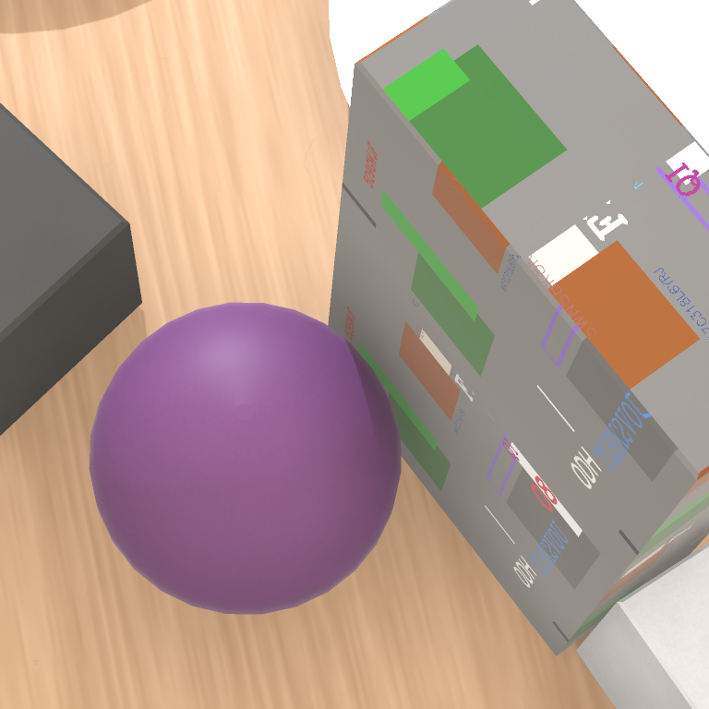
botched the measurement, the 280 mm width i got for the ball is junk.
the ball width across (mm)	70
